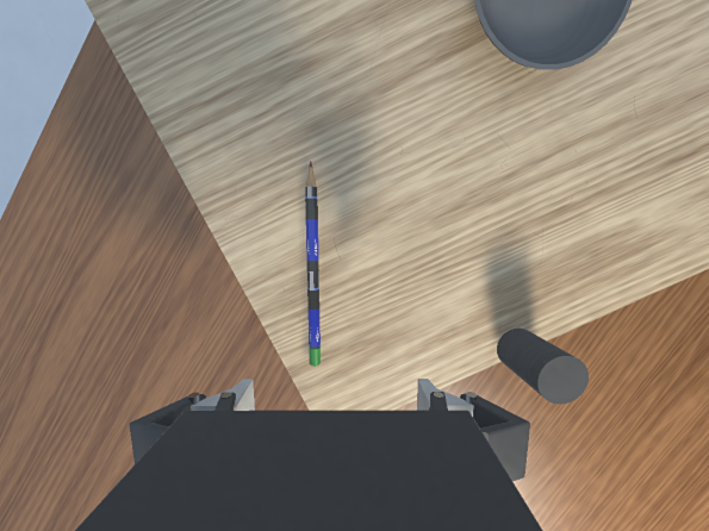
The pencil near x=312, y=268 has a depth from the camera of 20.3 cm.
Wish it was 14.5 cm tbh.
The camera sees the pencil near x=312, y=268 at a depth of 20.3 cm.
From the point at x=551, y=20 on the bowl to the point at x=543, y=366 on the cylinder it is 22 cm.
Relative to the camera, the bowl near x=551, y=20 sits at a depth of 19.2 cm.
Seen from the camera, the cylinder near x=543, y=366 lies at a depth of 17.6 cm.
